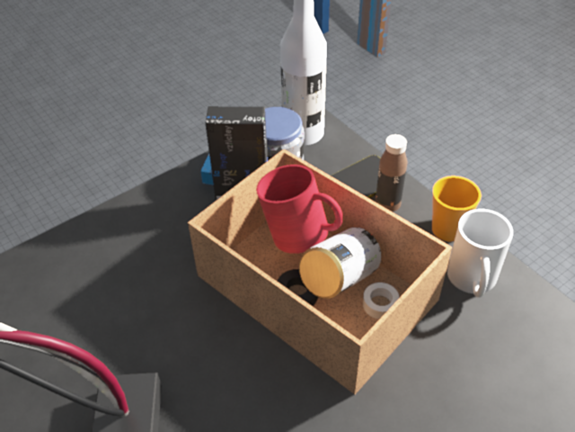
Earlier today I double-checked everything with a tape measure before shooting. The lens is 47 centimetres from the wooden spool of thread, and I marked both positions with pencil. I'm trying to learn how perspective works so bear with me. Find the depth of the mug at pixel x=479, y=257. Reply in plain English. The z-distance from the camera to the mug at pixel x=479, y=257 is 93.5 centimetres.
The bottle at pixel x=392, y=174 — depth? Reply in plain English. The distance from the camera to the bottle at pixel x=392, y=174 is 104.3 centimetres.
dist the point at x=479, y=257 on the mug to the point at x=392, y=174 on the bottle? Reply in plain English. In the real scene, the point at x=479, y=257 on the mug and the point at x=392, y=174 on the bottle are separated by 19.3 centimetres, point to point.
